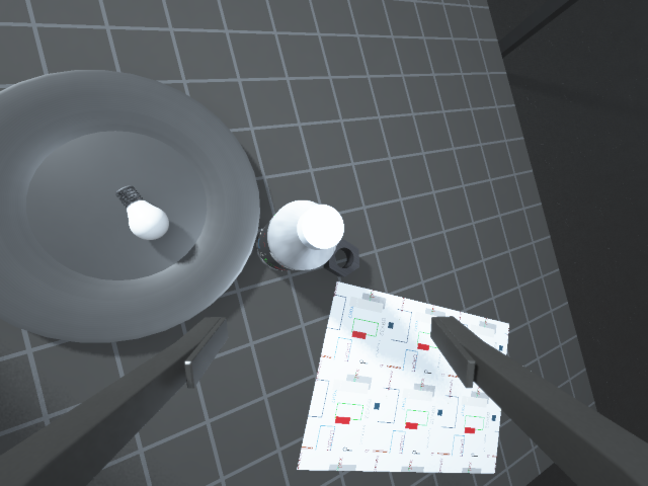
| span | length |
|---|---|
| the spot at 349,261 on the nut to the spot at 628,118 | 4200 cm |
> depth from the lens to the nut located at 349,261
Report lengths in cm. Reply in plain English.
Roughly 34 cm.
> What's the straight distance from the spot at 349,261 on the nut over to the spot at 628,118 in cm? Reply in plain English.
4200 cm can't be right. It looks like about 252.7 cm.
